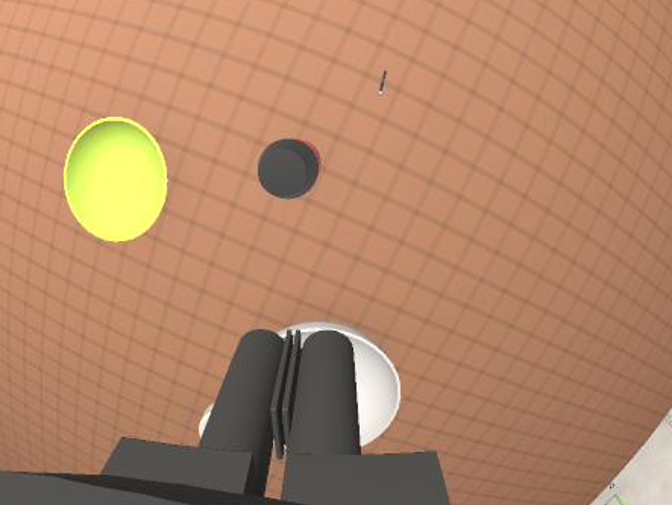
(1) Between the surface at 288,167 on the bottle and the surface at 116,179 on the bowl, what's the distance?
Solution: 211 mm
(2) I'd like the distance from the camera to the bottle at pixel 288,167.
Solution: 235 mm
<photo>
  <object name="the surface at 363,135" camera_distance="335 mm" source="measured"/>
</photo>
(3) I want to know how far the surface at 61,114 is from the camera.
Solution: 318 mm
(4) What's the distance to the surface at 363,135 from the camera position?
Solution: 335 mm
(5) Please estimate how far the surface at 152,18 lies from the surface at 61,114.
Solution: 136 mm
